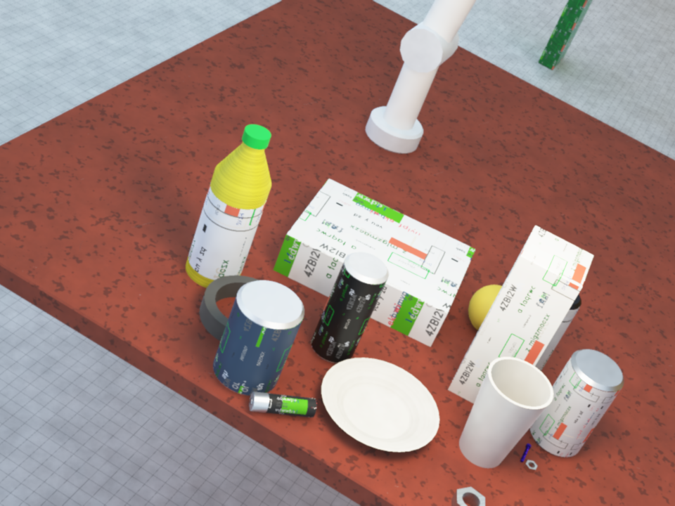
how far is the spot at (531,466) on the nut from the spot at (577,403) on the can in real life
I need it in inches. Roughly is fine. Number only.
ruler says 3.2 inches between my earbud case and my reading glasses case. 4
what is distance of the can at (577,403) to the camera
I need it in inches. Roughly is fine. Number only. 46
